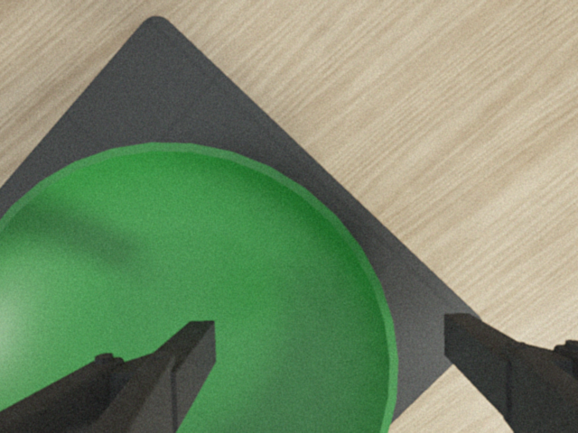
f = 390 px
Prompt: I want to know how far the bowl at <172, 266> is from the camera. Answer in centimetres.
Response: Depth: 17.2 centimeters.

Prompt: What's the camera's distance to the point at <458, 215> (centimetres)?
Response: Estimated at 16.5 centimeters.

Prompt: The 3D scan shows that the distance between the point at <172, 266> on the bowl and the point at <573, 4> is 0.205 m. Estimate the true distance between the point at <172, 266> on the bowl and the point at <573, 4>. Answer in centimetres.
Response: Straight line: 20.5 centimeters.

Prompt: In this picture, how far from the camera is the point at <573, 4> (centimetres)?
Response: 15.8 centimeters from the camera.

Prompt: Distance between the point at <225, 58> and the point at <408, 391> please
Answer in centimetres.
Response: I get 17 centimeters.

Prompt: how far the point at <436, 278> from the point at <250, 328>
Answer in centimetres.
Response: 8.6 centimeters

